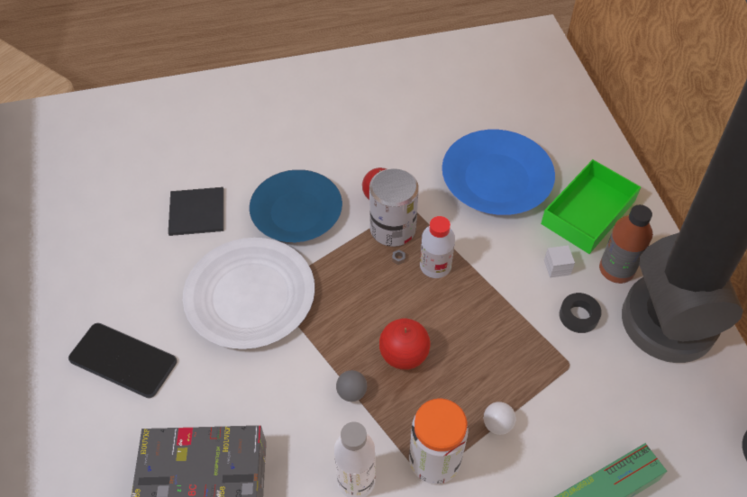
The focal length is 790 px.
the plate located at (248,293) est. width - 19.5 cm
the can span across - 7 cm
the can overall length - 12.4 cm
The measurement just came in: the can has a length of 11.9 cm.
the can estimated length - 11.9 cm
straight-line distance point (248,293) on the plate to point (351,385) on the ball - 22.8 cm
